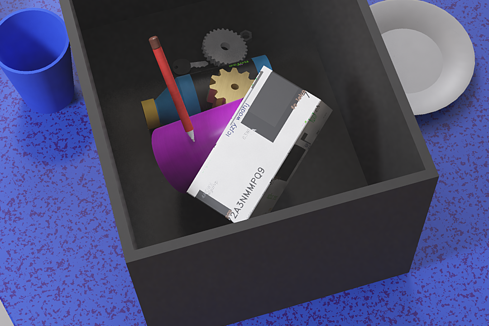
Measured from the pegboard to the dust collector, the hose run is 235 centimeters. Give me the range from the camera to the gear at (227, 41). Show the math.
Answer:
True size: about 4.8 cm
Endpoints: (202, 51), (243, 41)
Apparent size = sqrt((243 - 202)^2 + (51 - 41)^2) = 42 px
Focal length: about 1080 px
Distance from the camera = focal length * true size / apparent size = 1080 * 4.8 / 42 = 123.4 cm
